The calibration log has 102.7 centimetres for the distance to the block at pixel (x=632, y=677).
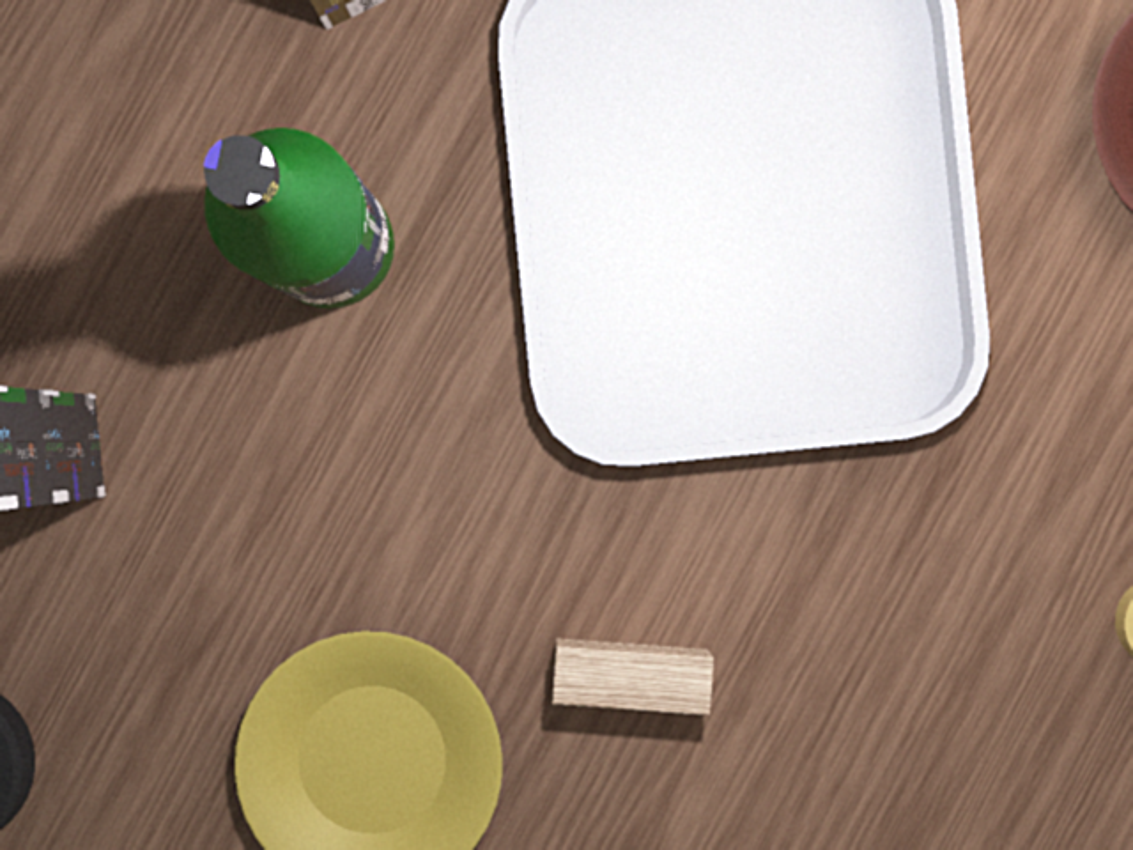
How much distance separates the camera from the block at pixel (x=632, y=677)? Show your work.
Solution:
Depth = 102.7 cm (from the question)
No estimate is needed, so the answer is 102.7 cm.
